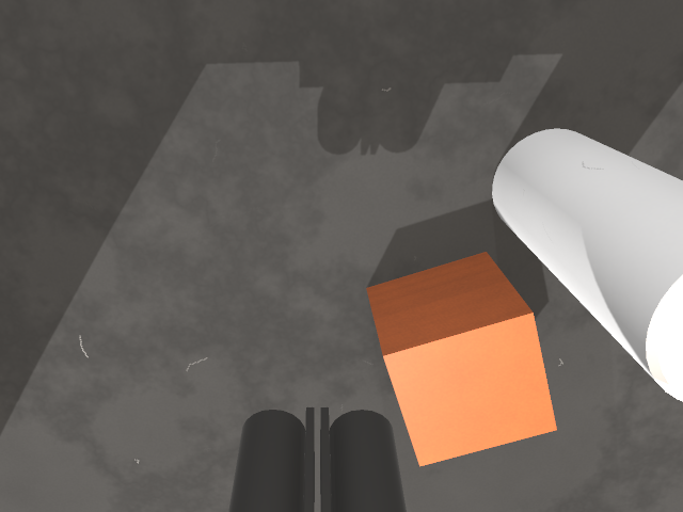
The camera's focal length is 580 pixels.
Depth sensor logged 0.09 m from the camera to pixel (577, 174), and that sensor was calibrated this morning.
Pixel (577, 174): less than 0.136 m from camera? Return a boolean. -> True
